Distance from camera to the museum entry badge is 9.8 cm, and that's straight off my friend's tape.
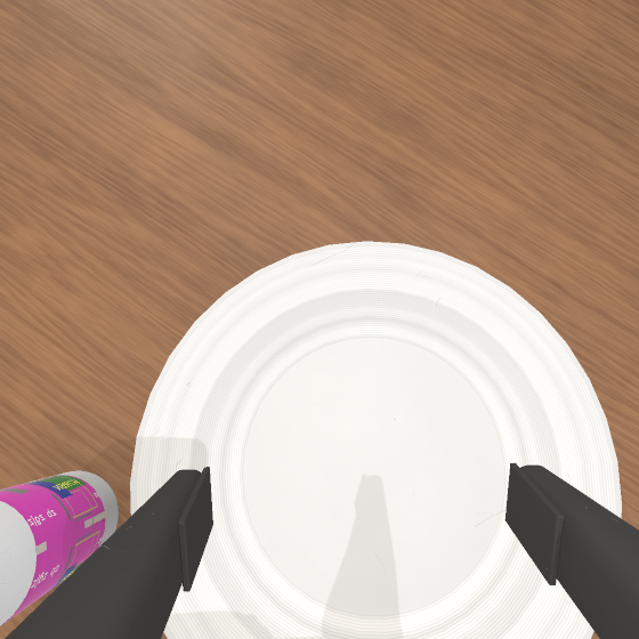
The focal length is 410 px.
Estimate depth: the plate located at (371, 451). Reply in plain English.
I'd estimate 22.5 cm.
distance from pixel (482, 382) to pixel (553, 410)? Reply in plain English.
I get 3.9 cm.
